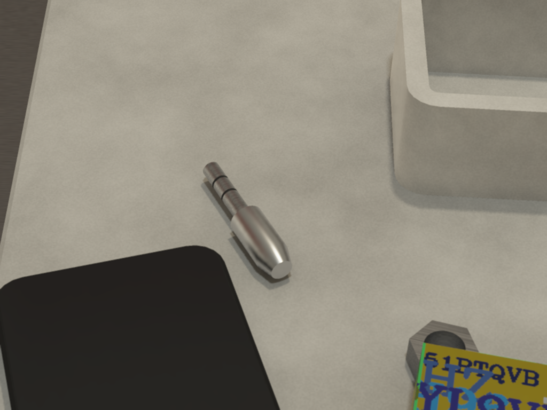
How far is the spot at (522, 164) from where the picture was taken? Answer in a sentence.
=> The spot at (522, 164) sits 40.9 cm from the camera.
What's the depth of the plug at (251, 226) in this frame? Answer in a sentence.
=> The z-distance from the camera to the plug at (251, 226) is 39 cm.
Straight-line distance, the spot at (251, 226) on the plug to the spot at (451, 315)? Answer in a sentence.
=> The Euclidean distance from the spot at (251, 226) on the plug to the spot at (451, 315) measures 7.3 cm.
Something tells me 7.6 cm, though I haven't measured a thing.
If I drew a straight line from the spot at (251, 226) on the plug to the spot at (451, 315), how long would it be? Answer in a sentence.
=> The Euclidean distance from the spot at (251, 226) on the plug to the spot at (451, 315) measures 7.3 cm.
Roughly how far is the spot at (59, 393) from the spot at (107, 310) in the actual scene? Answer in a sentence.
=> Measured point to point, the spot at (59, 393) and the spot at (107, 310) are 3.4 cm apart.
